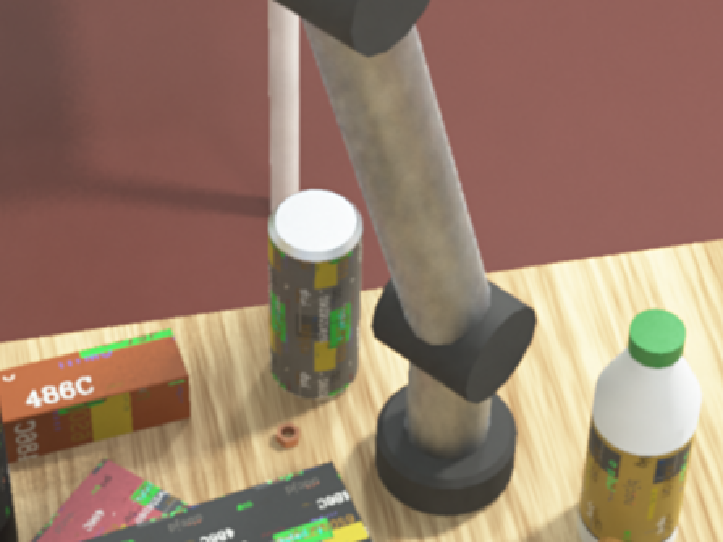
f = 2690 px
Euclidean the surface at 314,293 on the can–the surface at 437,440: 0.11 metres
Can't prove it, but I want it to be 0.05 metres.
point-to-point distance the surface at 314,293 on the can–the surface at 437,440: 0.11 metres
